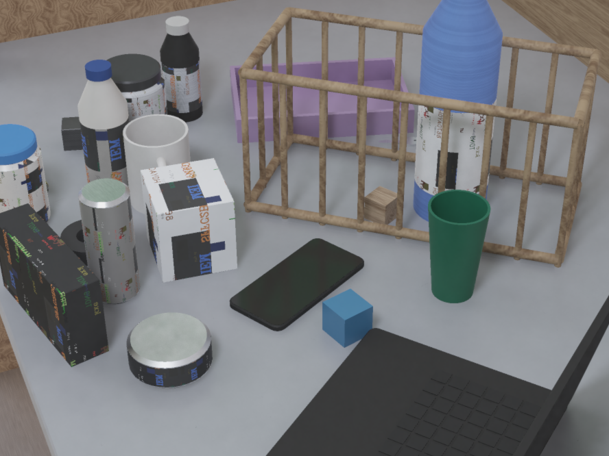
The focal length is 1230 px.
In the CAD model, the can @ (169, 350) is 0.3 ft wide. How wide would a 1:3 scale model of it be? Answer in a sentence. It works out to 0.1 ft.
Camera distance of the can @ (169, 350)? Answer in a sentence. The can @ (169, 350) sits 4.5 ft from the camera.
